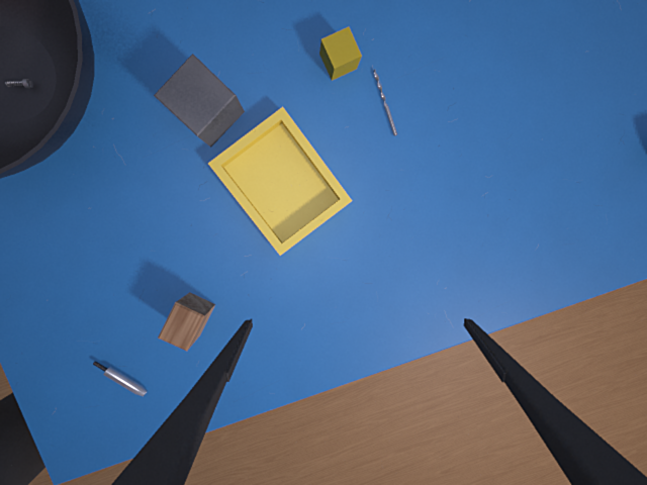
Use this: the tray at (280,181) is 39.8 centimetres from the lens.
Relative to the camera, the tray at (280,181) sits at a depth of 39.8 centimetres.
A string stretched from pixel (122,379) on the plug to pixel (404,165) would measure 41.8 centimetres.
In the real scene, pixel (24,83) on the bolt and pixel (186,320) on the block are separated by 30.5 centimetres, point to point.
